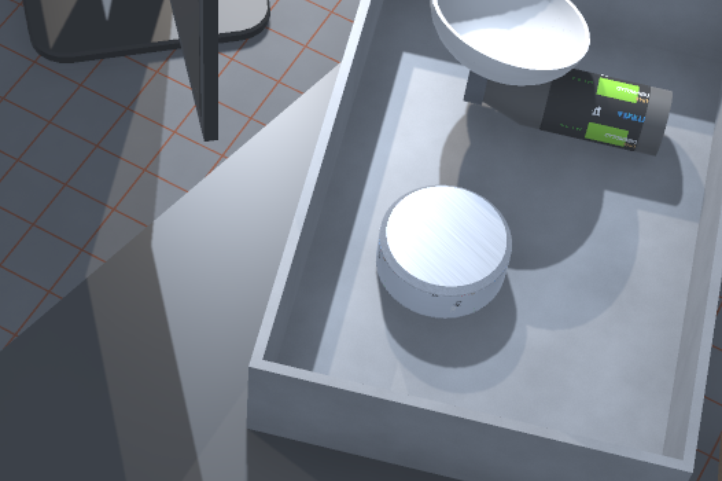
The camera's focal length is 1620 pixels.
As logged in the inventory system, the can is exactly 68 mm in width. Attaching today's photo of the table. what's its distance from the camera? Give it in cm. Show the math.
Real span ≈ 6.8 cm (your figure)
Edges: (379, 235), (507, 267)
Span in the image = √((507 - 379)² + (267 - 235)²) = 132 px
Depth = focal length · real span / span in the image = 1620 · 6.8 / 132 = 83.5 cm
